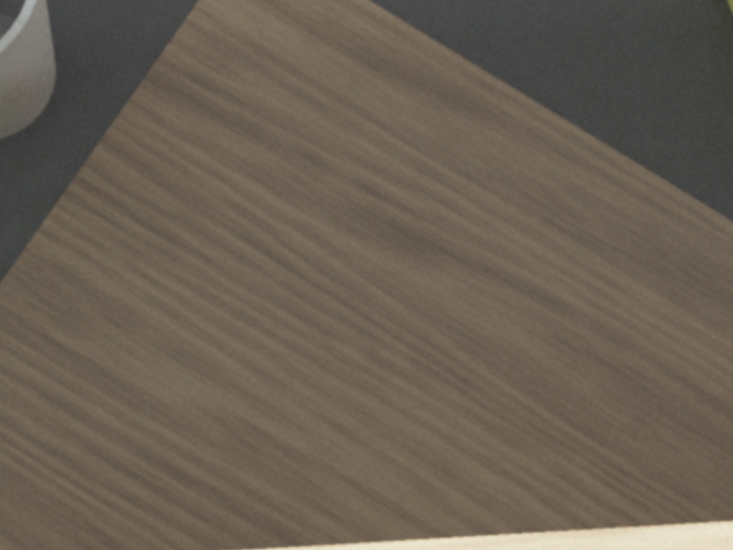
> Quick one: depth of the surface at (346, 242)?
870 mm
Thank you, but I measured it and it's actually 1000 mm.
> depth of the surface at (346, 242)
1000 mm
